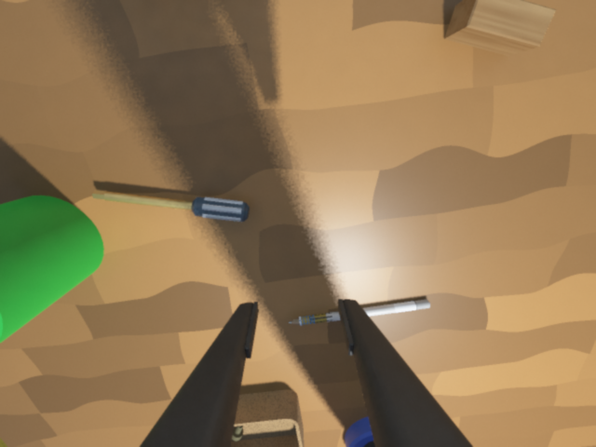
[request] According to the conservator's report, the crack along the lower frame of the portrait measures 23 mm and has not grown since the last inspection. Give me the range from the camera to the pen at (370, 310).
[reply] 275 mm.
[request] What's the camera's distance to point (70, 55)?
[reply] 194 mm.
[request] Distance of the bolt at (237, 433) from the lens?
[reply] 329 mm.
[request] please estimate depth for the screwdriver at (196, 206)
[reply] 219 mm.
